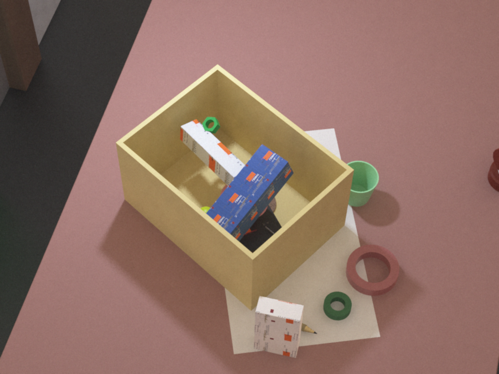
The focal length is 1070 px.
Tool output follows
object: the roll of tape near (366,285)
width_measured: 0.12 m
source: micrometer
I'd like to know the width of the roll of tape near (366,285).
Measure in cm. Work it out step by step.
Physical span = 12.0 cm (given)
So the width is 12.0 cm.
